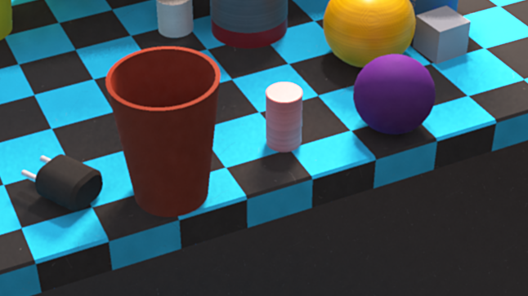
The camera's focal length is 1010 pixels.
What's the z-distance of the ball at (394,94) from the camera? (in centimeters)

68.6 centimeters.

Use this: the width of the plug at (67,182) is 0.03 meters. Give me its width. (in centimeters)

3 centimeters.

